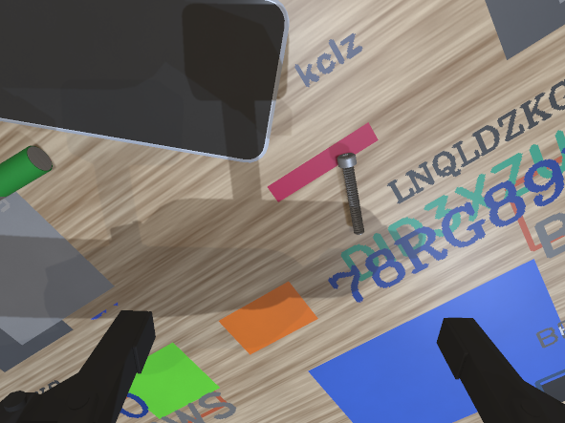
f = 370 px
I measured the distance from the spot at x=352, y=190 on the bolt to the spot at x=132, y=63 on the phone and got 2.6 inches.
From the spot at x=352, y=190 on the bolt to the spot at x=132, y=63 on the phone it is 2.6 inches.
